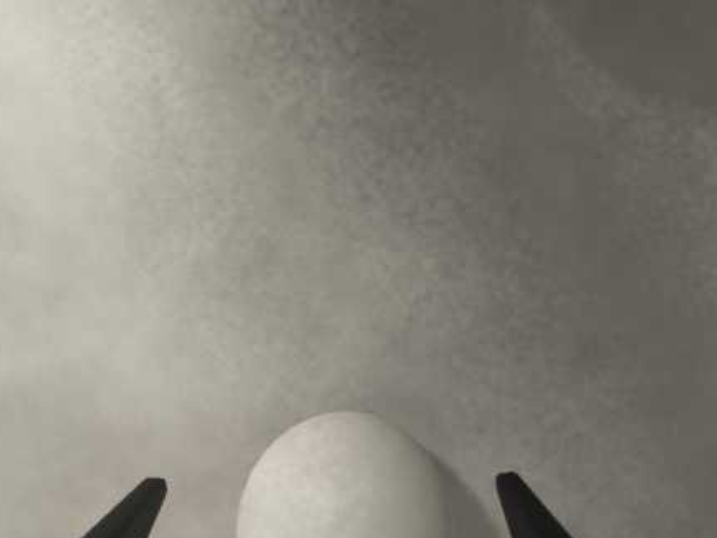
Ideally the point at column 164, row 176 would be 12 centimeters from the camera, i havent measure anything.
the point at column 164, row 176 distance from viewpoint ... 16 centimeters.
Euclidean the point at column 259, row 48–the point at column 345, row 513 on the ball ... 13 centimeters.
